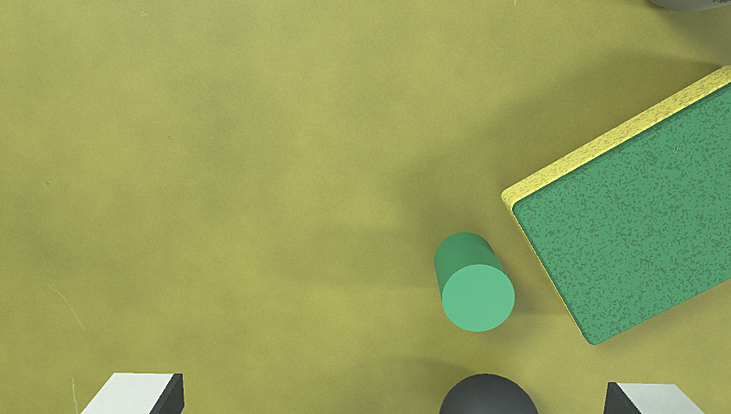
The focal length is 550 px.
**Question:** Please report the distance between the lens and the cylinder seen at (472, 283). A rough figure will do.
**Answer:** ~0.2 meters

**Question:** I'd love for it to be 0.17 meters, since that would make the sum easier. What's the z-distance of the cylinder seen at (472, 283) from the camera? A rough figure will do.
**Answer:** ~0.2 meters

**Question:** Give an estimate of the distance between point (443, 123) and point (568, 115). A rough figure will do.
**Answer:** ~0.05 meters

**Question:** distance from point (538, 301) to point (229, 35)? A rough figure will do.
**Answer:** ~0.17 meters

